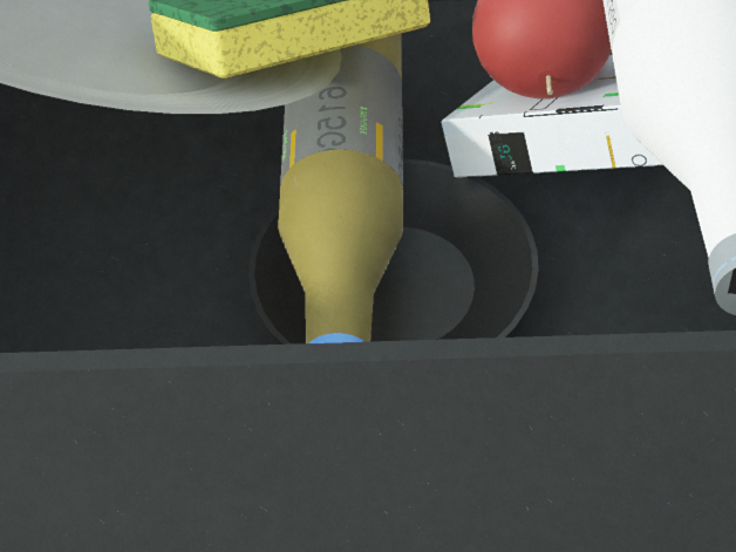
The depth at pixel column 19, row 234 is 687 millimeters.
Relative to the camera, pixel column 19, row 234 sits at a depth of 687 millimeters.
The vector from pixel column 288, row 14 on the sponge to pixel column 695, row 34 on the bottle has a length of 150 millimeters.
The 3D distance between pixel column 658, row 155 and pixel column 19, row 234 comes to 286 millimeters.
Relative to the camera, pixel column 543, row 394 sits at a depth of 480 millimeters.
